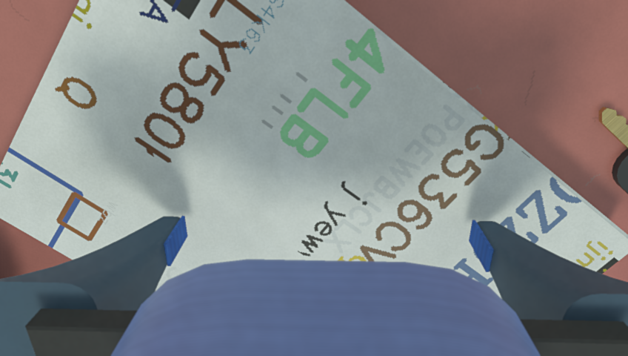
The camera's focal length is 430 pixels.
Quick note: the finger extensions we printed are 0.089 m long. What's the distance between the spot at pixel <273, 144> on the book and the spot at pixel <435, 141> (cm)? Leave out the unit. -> 5.1
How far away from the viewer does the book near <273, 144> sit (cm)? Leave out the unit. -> 13.5
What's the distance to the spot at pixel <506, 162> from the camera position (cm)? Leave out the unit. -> 13.4
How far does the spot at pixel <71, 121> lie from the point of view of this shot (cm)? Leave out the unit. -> 13.5
